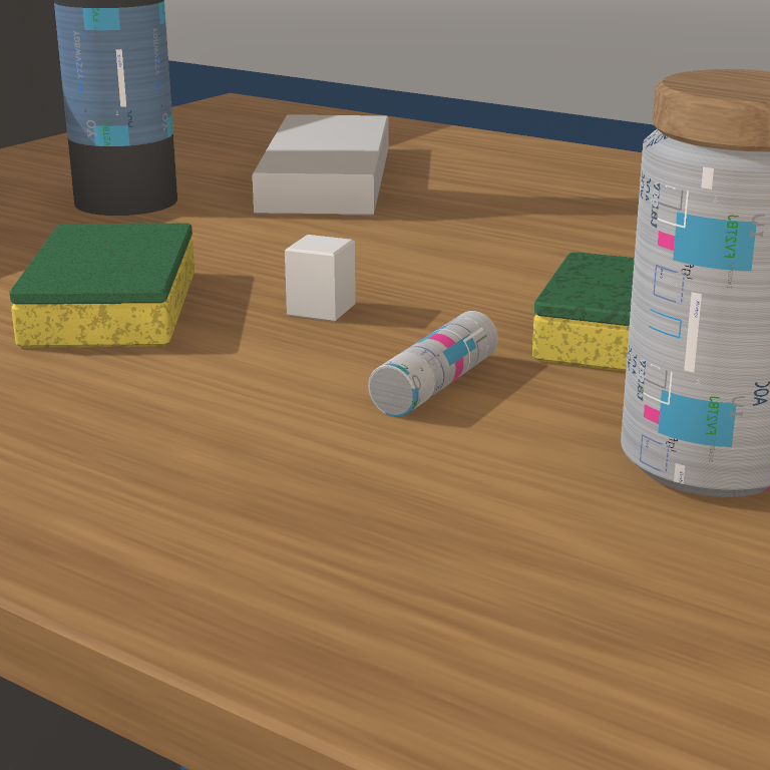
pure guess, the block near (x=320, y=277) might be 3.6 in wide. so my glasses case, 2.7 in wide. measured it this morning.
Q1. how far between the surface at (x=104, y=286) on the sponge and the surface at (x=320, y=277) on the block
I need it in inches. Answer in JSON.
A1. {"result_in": 3.7}

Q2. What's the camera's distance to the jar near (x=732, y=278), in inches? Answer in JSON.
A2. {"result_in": 16.2}

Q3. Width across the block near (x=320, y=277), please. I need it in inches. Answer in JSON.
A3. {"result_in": 1.2}

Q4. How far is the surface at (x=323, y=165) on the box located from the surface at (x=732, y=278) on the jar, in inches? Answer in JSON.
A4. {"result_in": 15.7}

